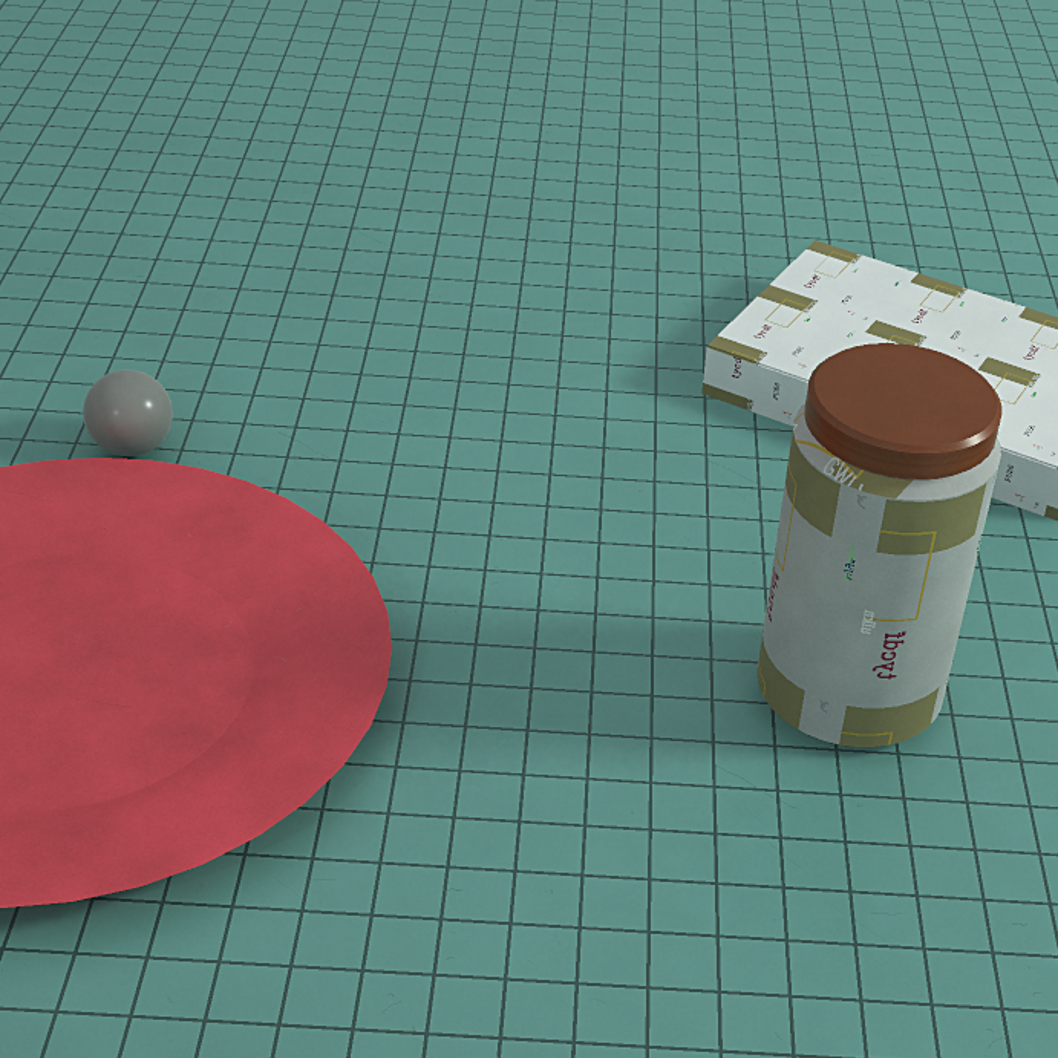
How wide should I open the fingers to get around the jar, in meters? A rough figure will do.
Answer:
0.07m
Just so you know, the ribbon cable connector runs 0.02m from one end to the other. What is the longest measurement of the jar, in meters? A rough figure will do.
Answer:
0.16m
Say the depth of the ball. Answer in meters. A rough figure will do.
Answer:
0.83m
